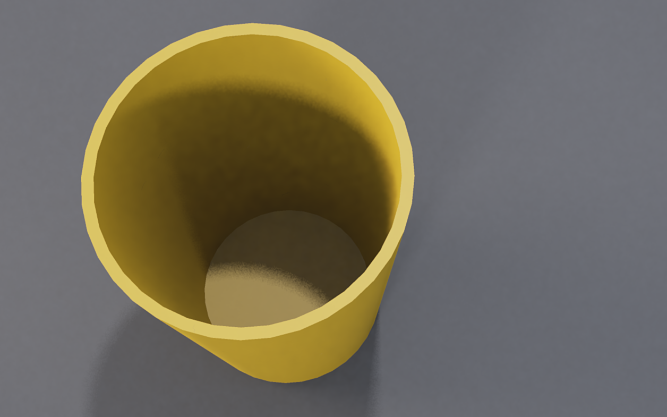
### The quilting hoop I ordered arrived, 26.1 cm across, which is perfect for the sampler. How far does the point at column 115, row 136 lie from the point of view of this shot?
38.6 cm

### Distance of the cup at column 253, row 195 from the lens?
46.7 cm

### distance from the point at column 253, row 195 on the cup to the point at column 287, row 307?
3.6 cm

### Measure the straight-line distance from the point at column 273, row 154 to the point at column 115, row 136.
7 cm

